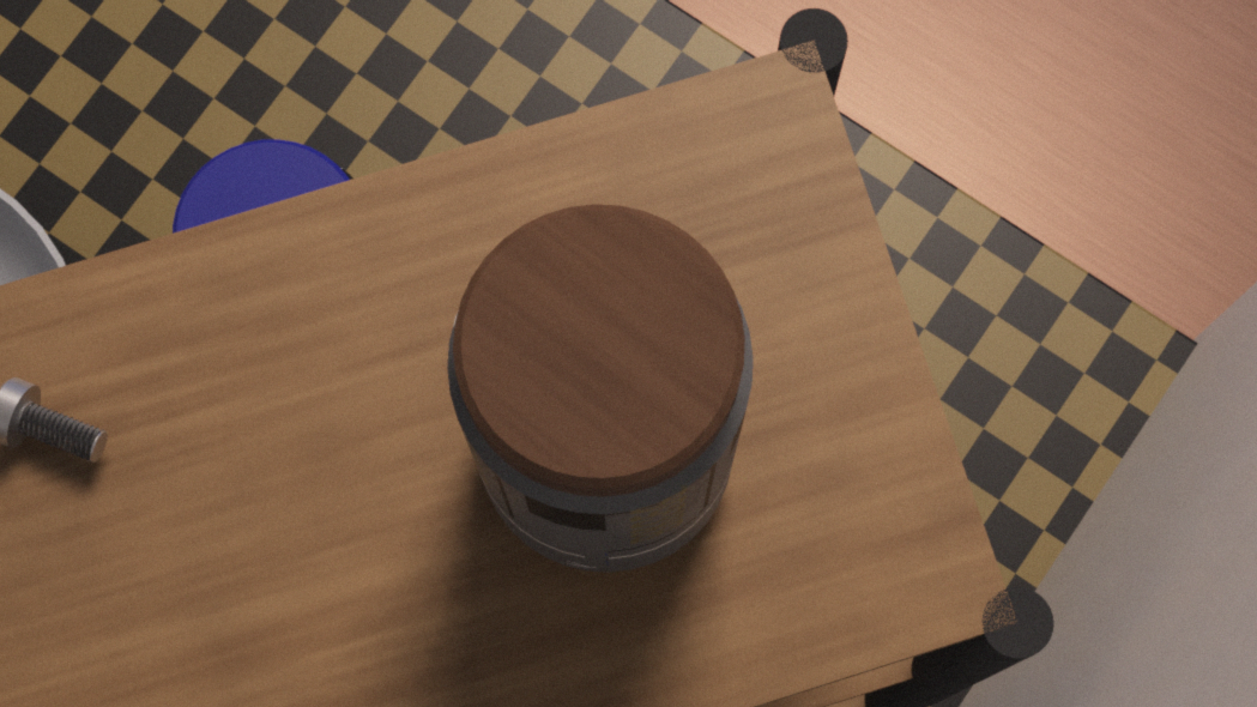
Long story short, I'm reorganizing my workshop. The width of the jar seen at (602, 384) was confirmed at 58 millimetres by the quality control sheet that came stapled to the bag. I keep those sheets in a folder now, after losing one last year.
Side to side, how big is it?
58 millimetres
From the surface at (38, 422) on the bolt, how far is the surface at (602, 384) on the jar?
162 millimetres
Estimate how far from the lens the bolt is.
478 millimetres
